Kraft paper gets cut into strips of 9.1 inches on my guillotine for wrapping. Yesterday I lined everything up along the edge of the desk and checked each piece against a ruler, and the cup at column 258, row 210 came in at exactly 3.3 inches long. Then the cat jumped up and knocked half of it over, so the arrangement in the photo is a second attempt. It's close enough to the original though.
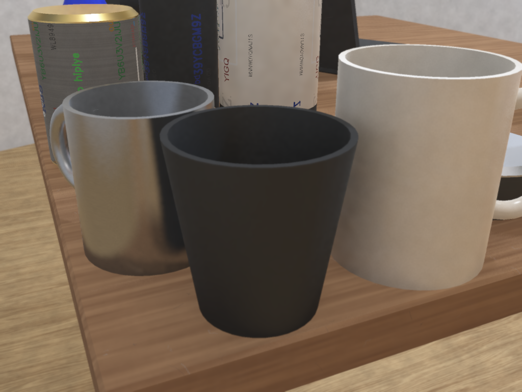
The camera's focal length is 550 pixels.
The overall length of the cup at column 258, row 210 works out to 3.3 inches.
